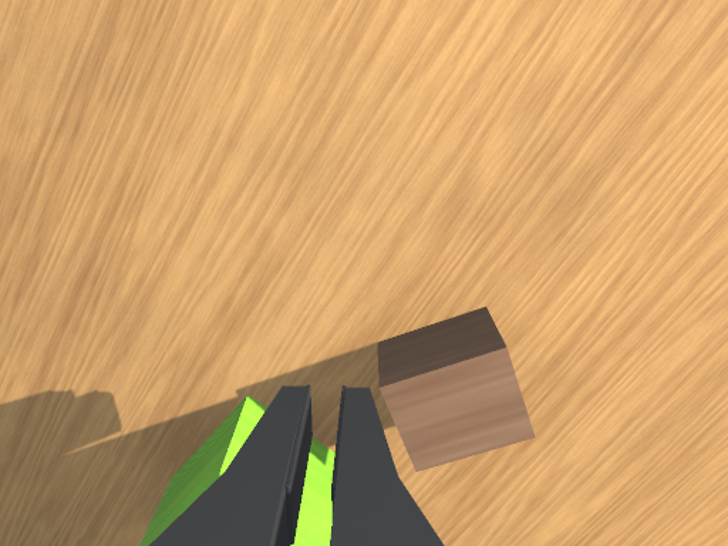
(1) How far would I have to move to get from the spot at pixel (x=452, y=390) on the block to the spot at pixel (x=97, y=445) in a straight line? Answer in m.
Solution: about 0.122m
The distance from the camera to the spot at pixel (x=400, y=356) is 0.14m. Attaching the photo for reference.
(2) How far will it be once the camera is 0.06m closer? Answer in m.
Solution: 0.08m
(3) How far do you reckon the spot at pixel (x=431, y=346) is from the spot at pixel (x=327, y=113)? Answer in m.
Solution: about 0.068m
